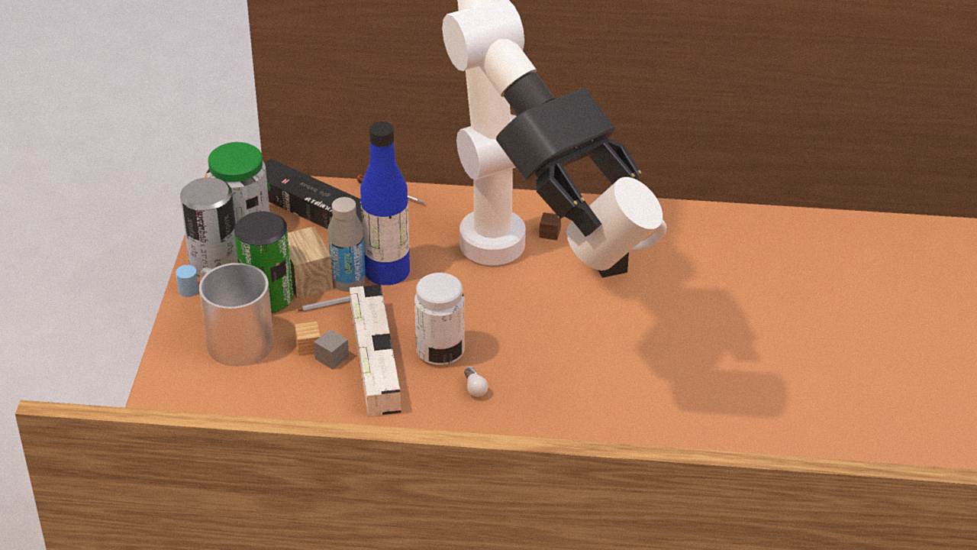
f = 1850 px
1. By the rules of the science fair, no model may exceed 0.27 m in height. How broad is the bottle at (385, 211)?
0.06 m
